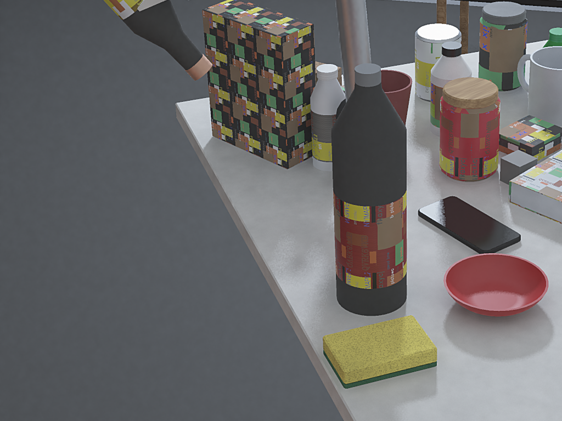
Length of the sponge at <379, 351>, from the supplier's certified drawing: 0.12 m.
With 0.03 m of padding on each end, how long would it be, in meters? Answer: 0.18 m
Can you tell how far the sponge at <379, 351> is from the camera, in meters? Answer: Roughly 1.5 m
